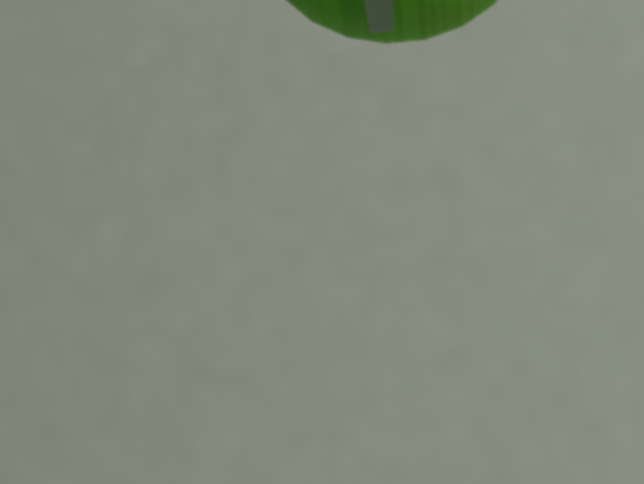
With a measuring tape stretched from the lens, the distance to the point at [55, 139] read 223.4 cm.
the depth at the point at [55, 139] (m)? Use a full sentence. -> Seen from the camera, the point at [55, 139] lies at a depth of 2.234 meters.
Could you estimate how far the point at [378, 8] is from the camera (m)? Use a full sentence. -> The z-distance from the camera to the point at [378, 8] is 1.073 meters.
